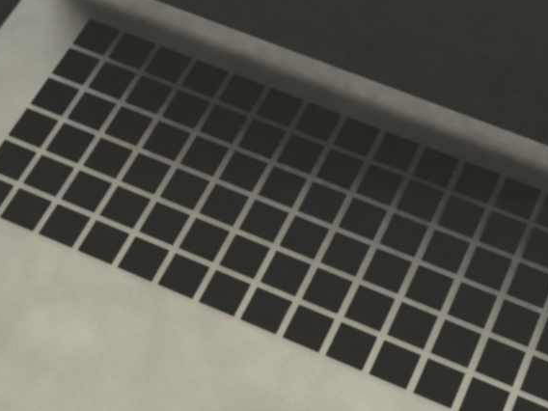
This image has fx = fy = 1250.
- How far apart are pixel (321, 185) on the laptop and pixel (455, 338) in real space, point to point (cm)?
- Estimated: 9 cm.
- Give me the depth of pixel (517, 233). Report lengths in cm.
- It's 53.3 cm away.
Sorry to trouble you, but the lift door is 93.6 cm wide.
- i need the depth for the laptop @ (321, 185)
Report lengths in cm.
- It's about 54.5 cm away.
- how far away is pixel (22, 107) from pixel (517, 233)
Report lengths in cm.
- approx 22.7 cm
